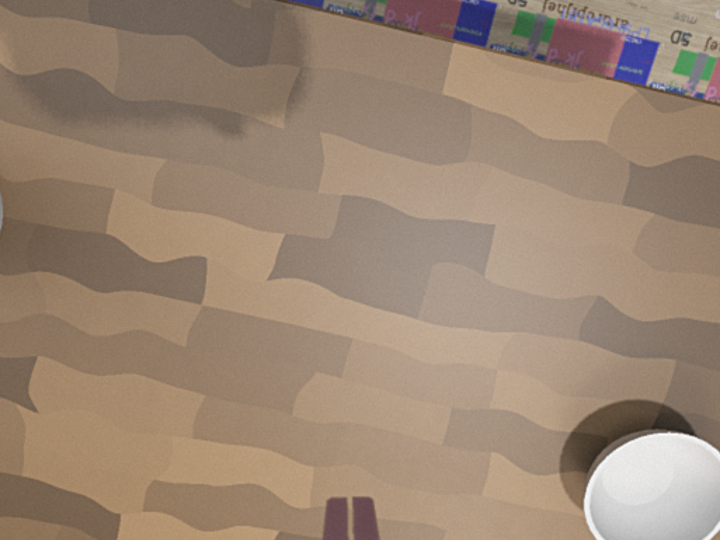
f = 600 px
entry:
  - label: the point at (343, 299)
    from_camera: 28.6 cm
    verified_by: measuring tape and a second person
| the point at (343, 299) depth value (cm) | 28.6 |
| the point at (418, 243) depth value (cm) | 28 |
